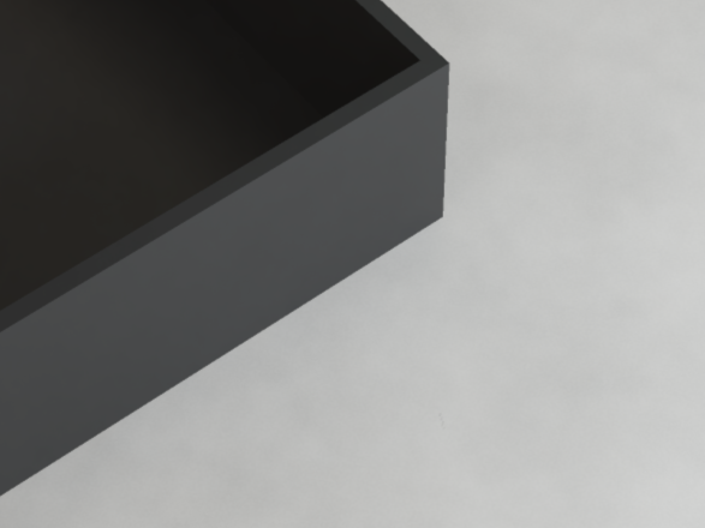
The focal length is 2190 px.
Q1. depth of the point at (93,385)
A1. About 0.644 m

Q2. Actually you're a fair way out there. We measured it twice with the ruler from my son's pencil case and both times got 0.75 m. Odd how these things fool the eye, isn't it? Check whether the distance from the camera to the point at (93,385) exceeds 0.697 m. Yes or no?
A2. Yes

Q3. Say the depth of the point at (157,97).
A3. About 0.863 m

